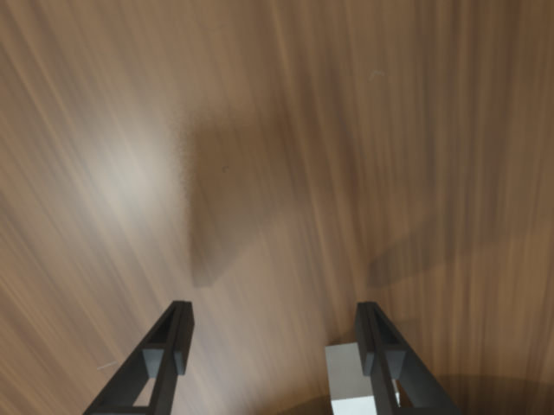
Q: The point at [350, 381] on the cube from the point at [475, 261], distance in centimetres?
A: 6.3 centimeters
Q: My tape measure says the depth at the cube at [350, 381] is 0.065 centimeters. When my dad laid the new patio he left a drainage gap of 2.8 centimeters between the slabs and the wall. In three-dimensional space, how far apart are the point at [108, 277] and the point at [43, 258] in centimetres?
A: 2.2 centimeters
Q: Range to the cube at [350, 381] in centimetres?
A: Roughly 16.4 centimeters. The 0.065 centimeters figure must have the wrong number or unit.
